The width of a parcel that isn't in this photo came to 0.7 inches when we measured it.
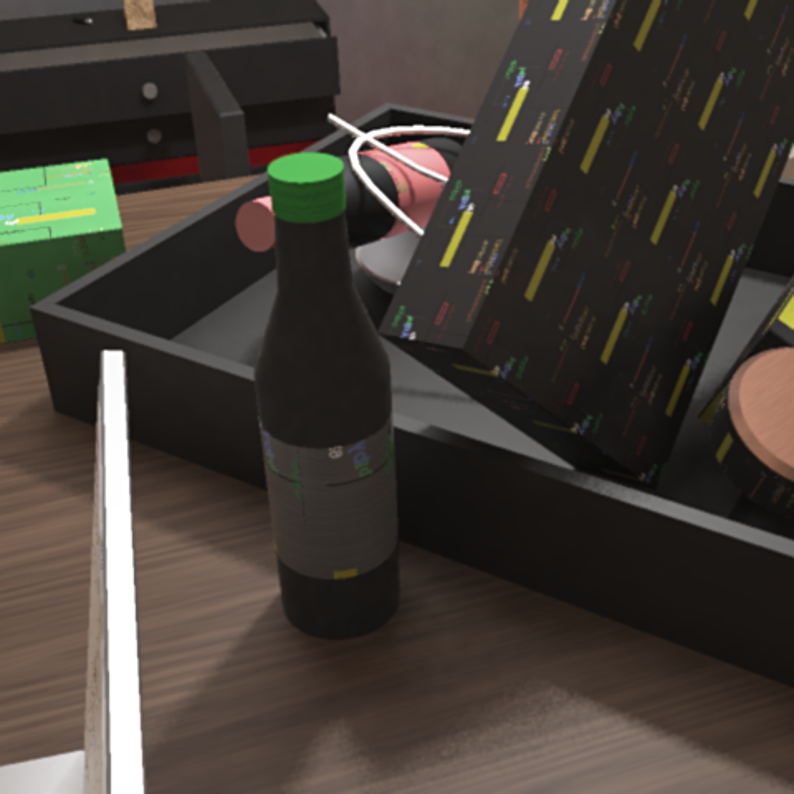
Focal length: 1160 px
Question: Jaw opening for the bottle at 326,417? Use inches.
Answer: Around 2.3 inches across.

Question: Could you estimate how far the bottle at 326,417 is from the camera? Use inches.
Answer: 19.2 inches or so.

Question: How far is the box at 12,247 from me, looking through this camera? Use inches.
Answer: It's 30.2 inches away.

